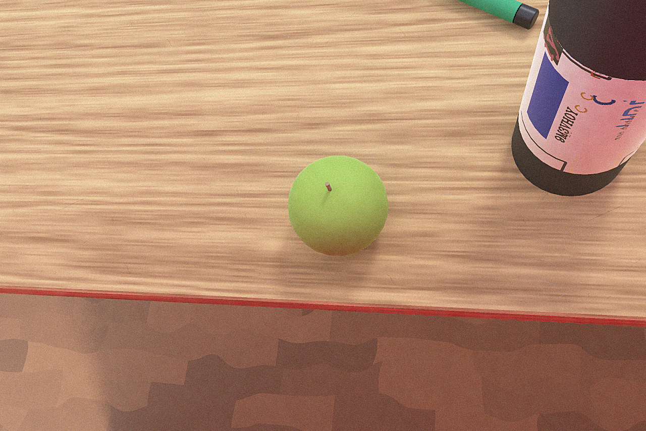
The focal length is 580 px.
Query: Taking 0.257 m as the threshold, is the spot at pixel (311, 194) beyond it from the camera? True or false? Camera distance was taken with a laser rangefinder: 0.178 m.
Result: False
